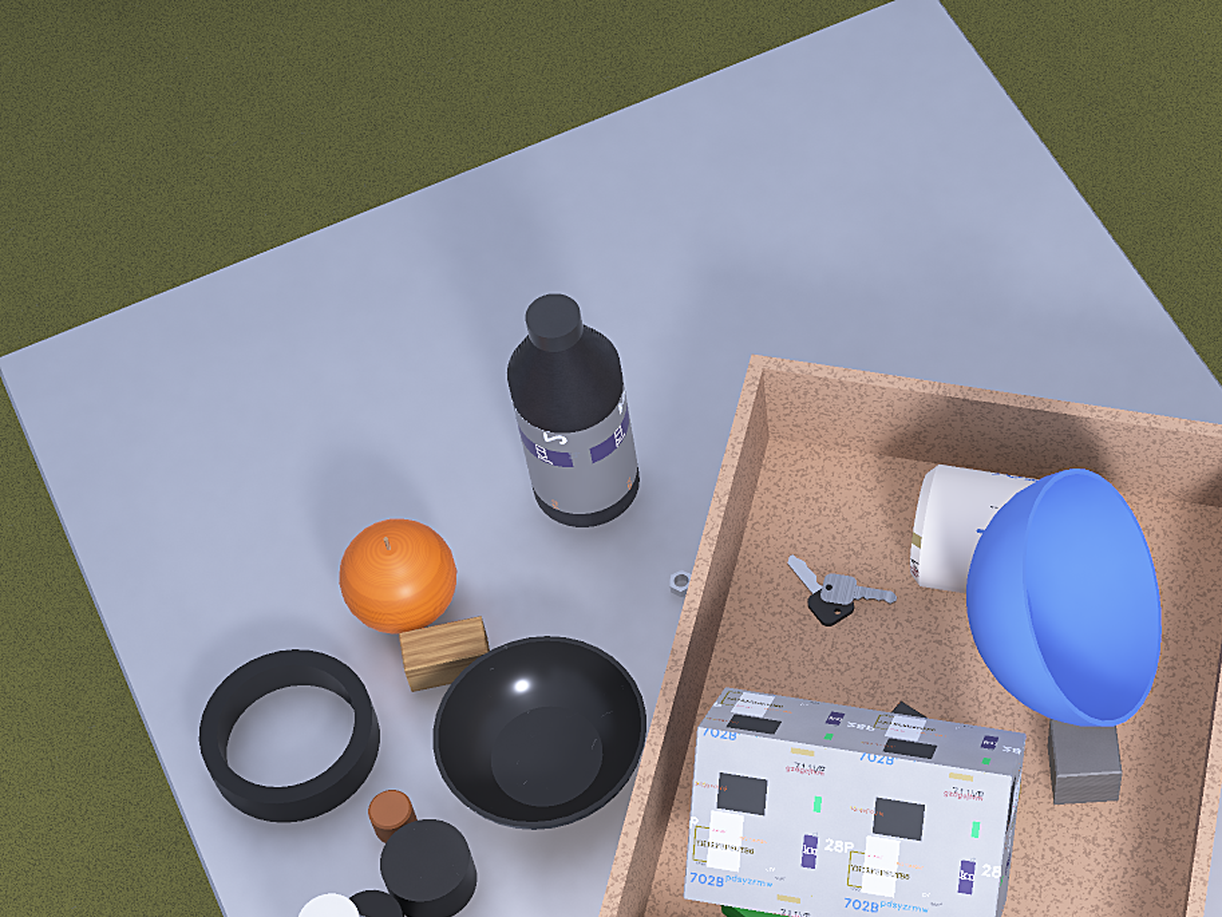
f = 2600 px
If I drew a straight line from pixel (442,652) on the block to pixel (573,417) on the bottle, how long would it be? Approximately 0.15 metres.
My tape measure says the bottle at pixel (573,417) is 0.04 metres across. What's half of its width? 0.02 metres.
